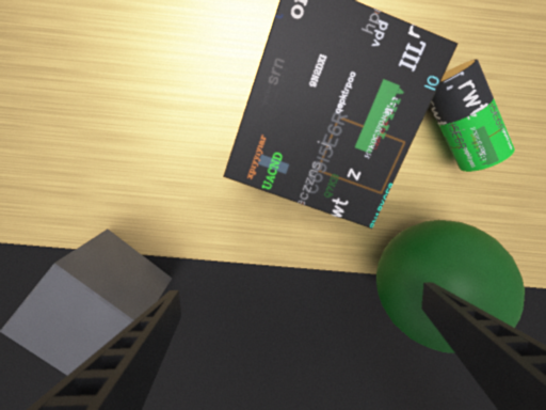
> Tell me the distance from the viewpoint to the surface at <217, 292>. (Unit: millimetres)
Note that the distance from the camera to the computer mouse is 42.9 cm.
Roughly 202 millimetres
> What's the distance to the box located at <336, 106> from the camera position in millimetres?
Roughly 125 millimetres
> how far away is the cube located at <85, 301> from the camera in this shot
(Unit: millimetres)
Roughly 147 millimetres
